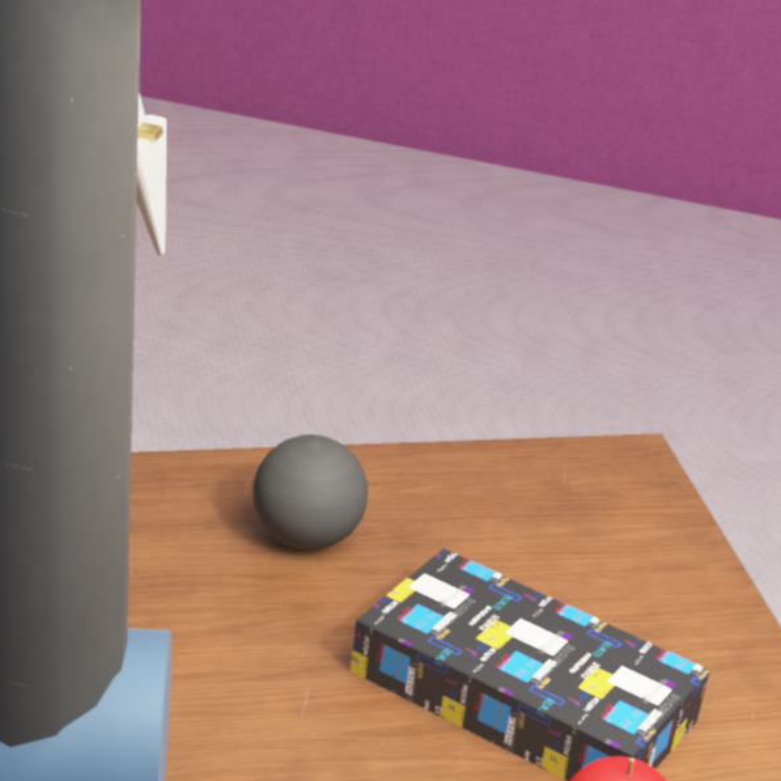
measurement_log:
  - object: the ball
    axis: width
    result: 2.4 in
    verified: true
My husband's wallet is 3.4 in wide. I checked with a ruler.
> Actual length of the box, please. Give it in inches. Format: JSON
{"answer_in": 6.3}
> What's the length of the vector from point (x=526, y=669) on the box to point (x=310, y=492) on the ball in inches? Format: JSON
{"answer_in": 6.3}
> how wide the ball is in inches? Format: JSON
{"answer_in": 2.4}
